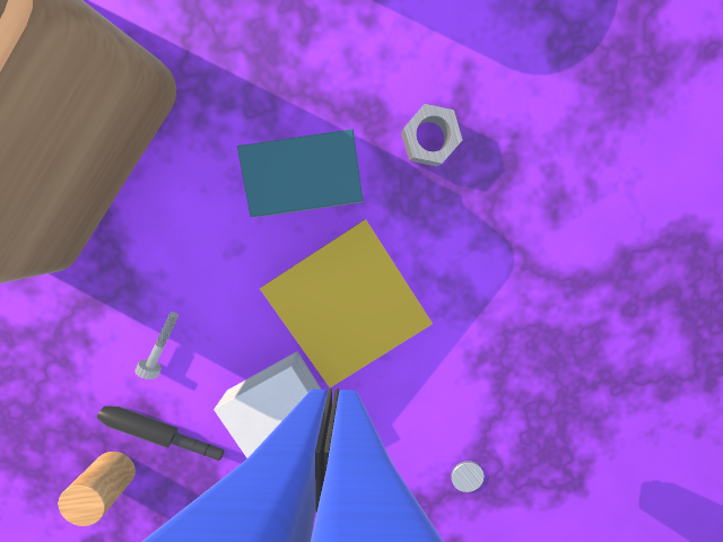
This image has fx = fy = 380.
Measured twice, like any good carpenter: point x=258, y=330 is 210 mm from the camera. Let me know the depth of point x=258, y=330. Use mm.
210

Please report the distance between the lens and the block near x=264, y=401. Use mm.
194

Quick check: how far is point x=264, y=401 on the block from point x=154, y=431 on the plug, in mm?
68

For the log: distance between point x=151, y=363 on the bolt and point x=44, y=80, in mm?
137

